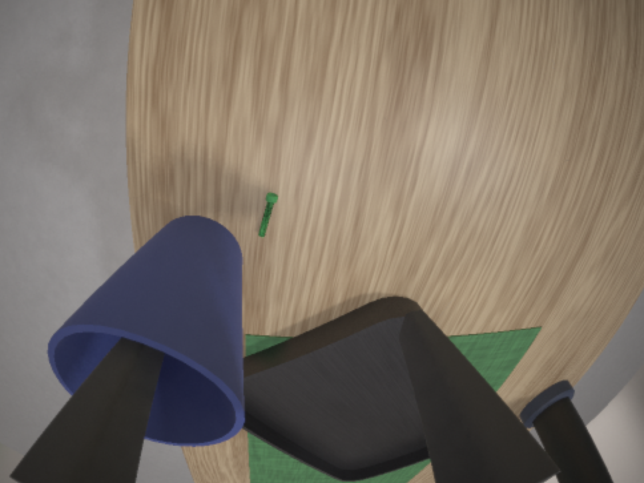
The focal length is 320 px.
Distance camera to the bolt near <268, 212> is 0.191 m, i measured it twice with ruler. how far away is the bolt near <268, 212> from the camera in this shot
0.191 m.
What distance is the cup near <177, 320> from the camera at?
Approx. 0.103 m.
